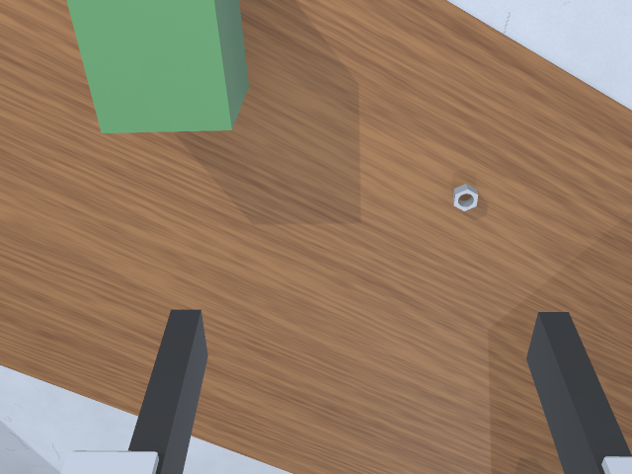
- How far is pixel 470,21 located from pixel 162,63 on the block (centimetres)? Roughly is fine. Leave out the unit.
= 11
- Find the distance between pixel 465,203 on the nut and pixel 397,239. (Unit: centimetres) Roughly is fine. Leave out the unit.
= 4
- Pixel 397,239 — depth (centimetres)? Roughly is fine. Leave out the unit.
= 30
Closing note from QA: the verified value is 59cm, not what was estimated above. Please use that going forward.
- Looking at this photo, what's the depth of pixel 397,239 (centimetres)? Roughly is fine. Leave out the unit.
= 59
